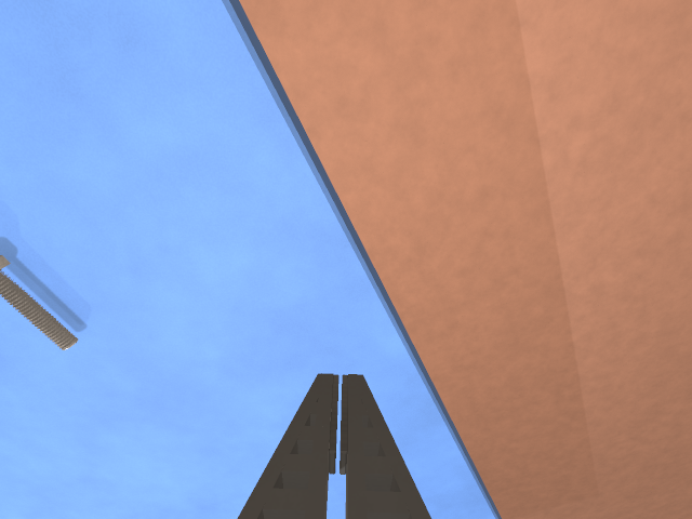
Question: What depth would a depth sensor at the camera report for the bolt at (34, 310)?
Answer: 14.9 centimetres

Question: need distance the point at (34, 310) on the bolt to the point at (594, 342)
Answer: 159.3 centimetres

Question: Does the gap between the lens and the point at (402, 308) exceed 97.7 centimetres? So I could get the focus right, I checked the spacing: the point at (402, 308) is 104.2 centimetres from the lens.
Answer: yes

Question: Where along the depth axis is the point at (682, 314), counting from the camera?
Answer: 110.9 centimetres

